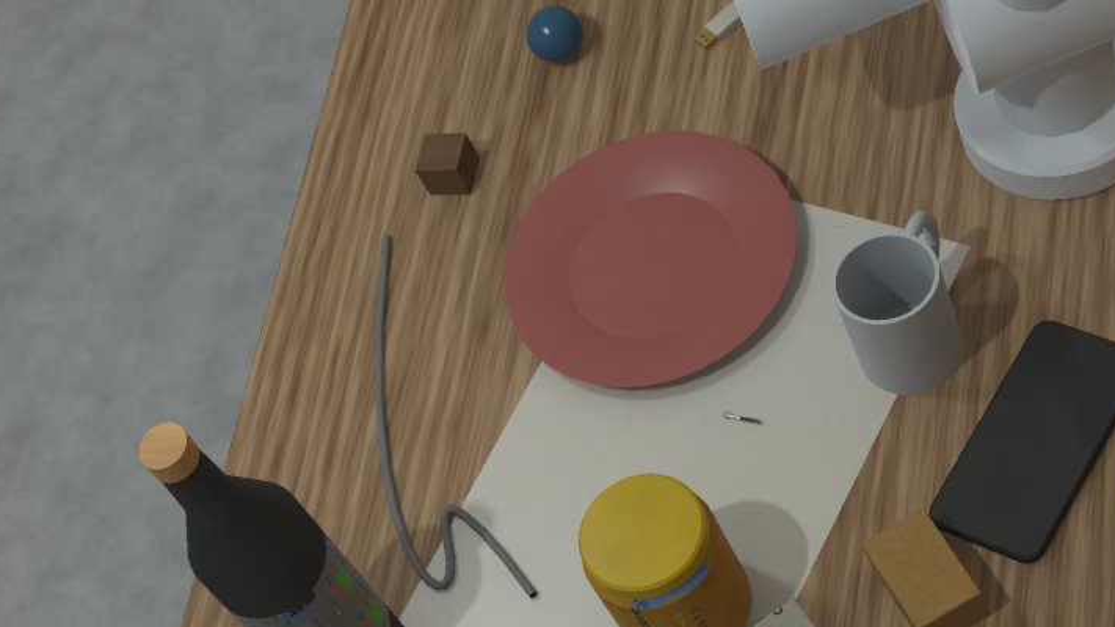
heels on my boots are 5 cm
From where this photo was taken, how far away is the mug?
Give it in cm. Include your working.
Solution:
Actual span ≈ 6.7 cm
Endpoints: (842, 319), (948, 295)
Span in the image = sqrt((948 - 842)^2 + (319 - 295)^2) = 109 px
Focal length ≈ 2440 px
Distance = focal length * actual span / span in the image = 2440 * 6.7 / 109 = 150.0 cm
